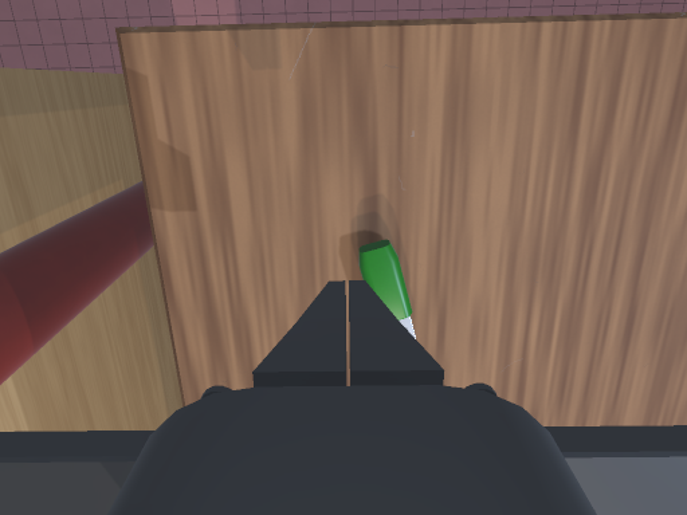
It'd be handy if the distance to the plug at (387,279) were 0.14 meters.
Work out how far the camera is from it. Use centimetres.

16.5 centimeters

